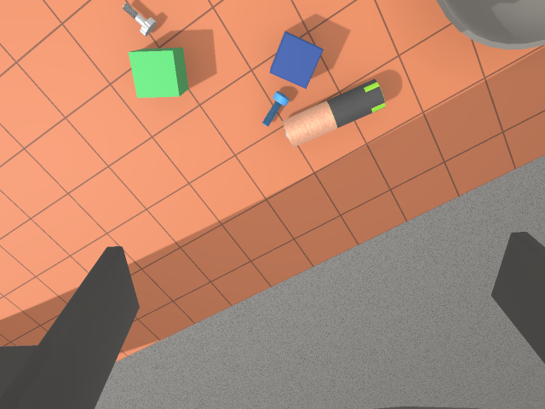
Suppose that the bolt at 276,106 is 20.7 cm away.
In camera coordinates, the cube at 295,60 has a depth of 18.2 cm.
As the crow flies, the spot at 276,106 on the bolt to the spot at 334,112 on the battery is 3.3 cm.
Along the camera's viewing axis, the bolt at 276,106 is 20.7 cm out.
